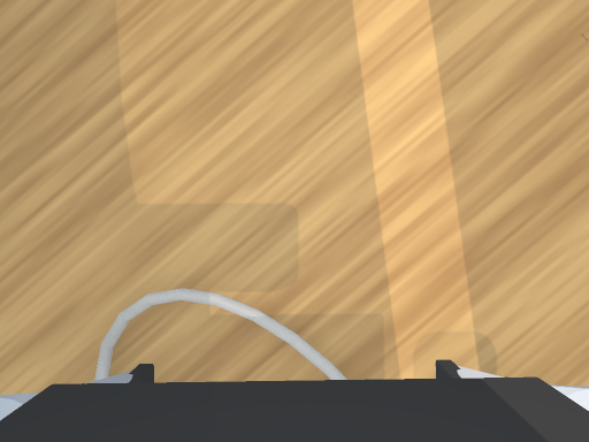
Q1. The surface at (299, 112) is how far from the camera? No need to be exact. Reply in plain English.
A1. Somewhere near 13 cm.

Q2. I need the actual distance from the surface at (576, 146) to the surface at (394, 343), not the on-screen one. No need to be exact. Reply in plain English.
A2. It comes to 9 cm.

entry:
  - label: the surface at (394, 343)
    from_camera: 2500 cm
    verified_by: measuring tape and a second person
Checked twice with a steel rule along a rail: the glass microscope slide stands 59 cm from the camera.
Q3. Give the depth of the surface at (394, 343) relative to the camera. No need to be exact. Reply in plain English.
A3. That 2500 cm doesn't fit this picture. I'd estimate 13 cm.

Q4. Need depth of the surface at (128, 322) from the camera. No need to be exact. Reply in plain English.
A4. Approximately 13 cm.

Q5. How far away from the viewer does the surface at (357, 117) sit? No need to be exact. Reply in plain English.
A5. 13 cm from the camera.

